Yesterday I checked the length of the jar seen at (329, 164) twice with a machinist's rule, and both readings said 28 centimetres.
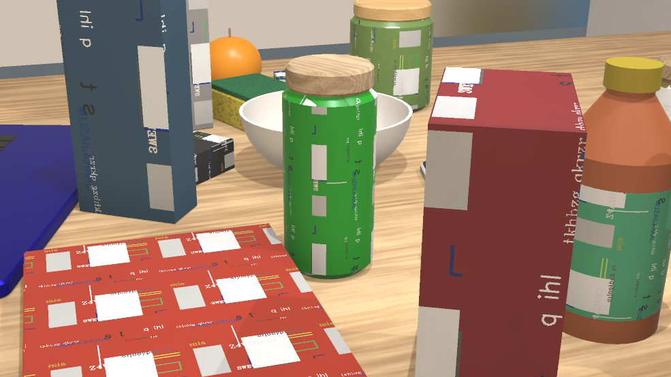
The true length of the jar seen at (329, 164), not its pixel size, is 28 centimetres.
